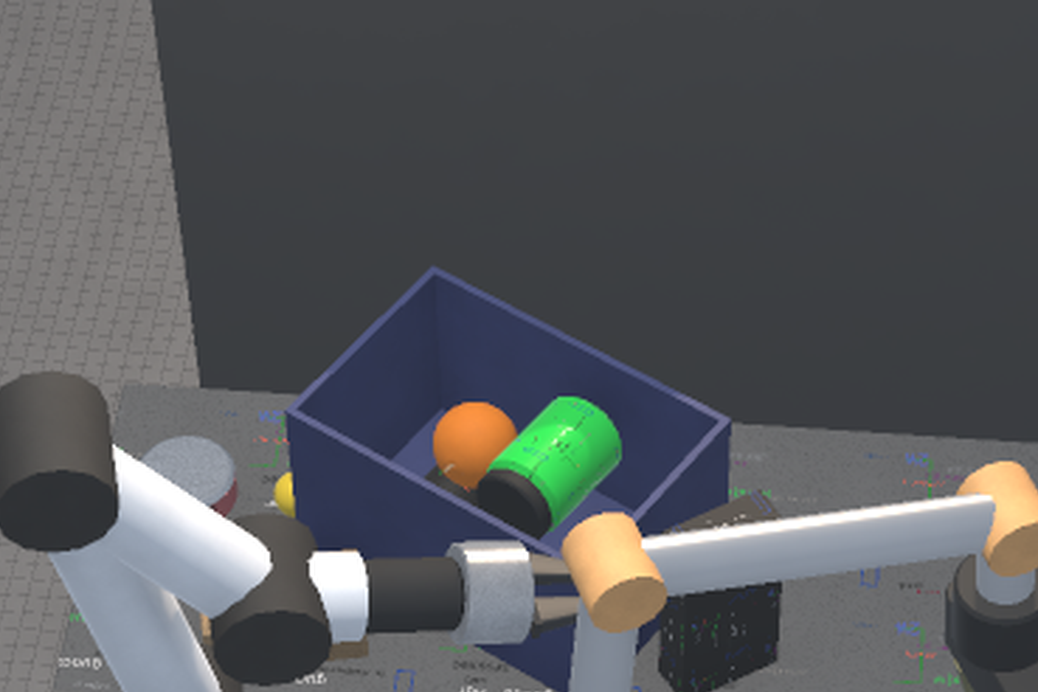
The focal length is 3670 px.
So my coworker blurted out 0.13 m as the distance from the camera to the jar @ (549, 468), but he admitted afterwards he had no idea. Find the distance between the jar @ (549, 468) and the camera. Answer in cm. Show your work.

Physical size ≈ 7.0 cm
Endpoints: (519, 437), (580, 499)
Size in pixels = √((580 - 519)² + (499 - 437)²) = 87 px
Distance = focal length · physical size / size in pixels = 3670 · 7.0 / 87 = 295.3 cm
